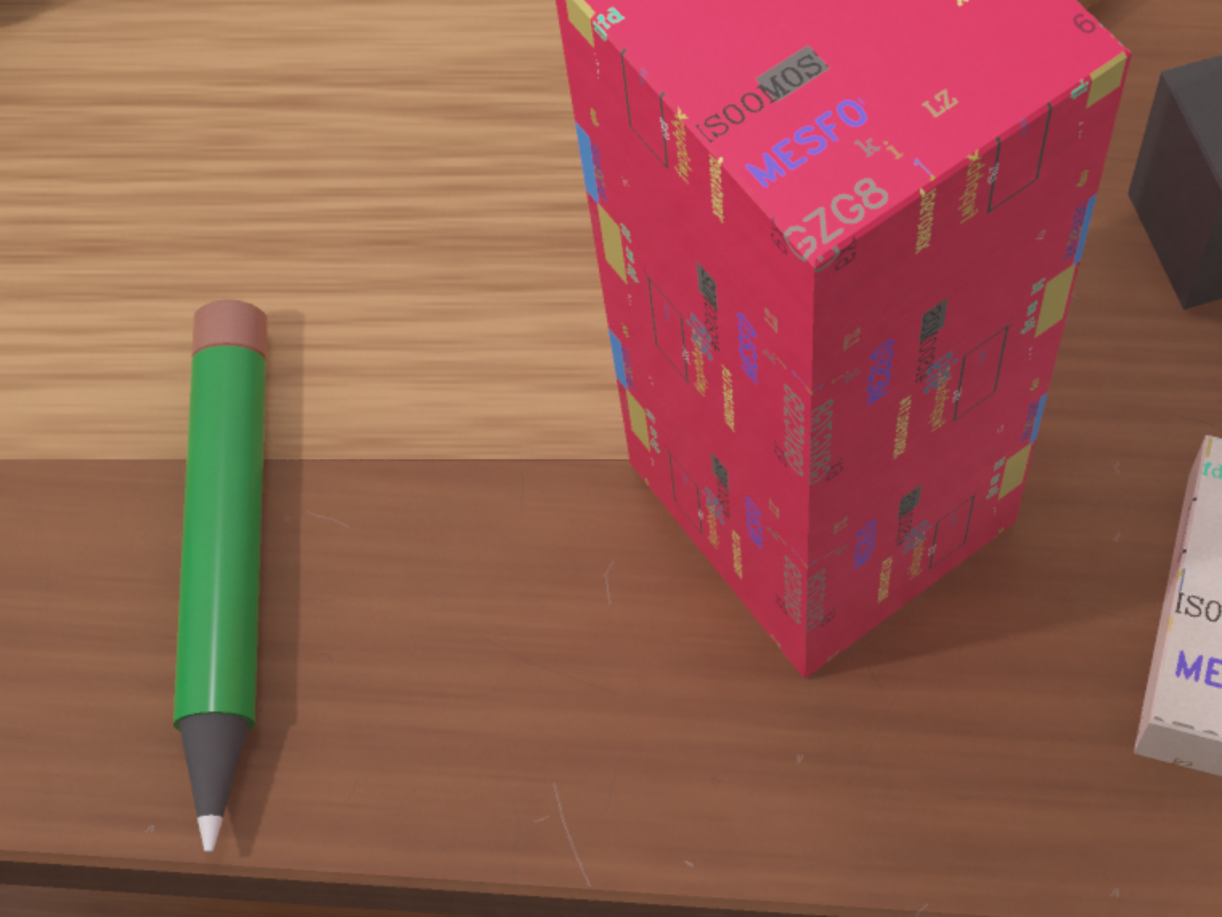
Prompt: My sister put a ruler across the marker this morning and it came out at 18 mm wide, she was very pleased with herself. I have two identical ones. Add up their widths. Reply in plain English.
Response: That comes to 36 mm.

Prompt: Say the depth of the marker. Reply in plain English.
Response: The marker is at a depth of 498 mm.

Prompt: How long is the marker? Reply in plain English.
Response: The span of the marker along its longest direction is 139 mm.

